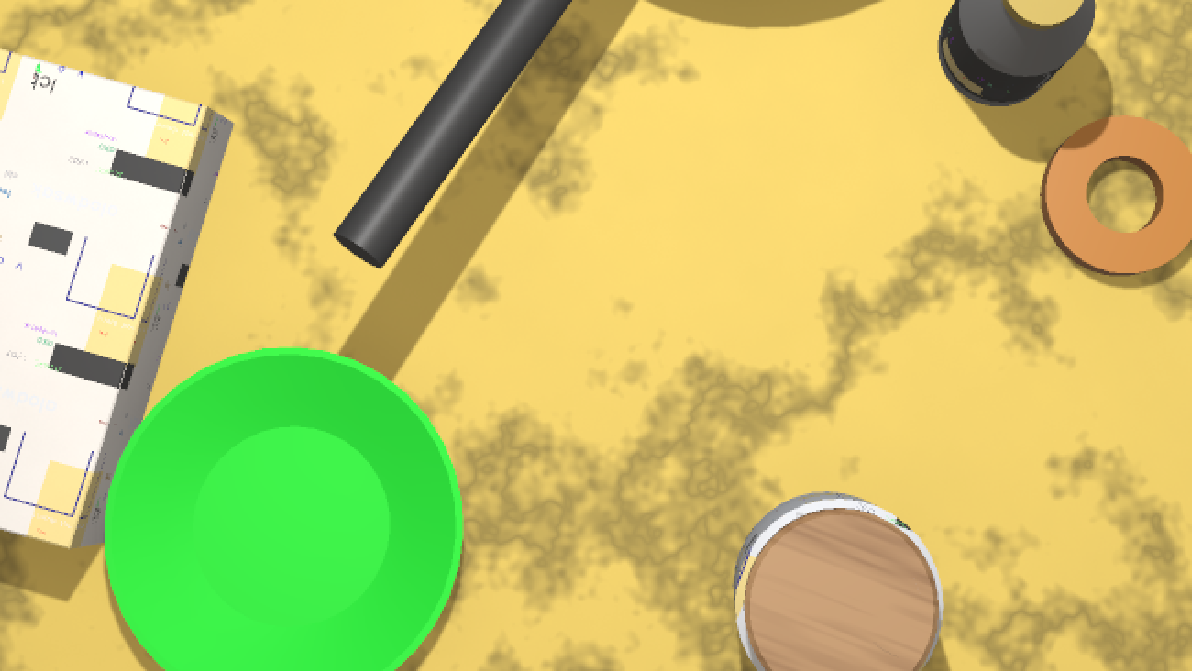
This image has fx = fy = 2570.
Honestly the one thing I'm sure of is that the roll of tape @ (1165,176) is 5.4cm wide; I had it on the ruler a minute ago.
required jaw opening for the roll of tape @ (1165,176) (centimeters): 5.4
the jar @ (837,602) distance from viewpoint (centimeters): 74.4
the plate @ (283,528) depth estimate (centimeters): 84.5
